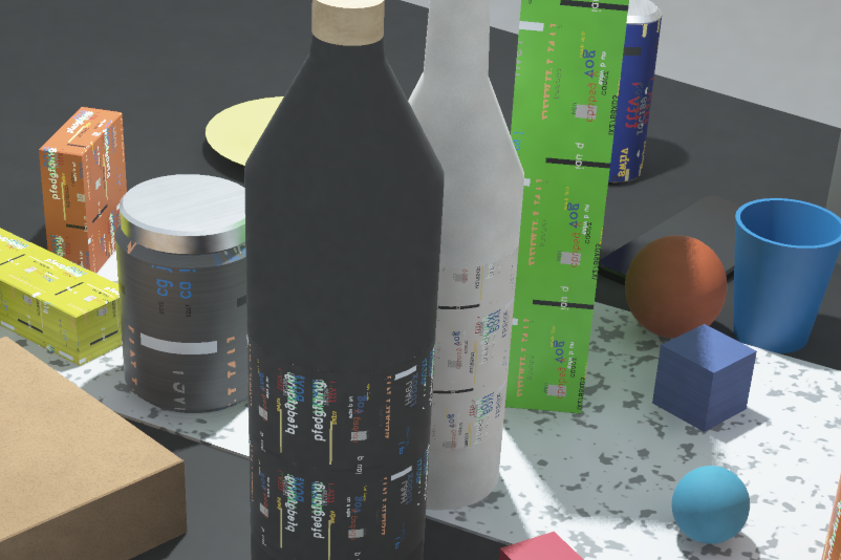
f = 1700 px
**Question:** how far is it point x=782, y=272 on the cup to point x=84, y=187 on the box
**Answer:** That's roughly 0.448 meters.

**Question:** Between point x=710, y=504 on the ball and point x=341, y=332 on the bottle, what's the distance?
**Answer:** Close to 0.253 meters.

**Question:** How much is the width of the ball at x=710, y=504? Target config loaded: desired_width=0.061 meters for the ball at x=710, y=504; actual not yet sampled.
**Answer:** Looks like 0.041 meters.

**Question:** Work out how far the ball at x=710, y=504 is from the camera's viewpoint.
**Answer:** It's roughly 0.91 meters from the lens.

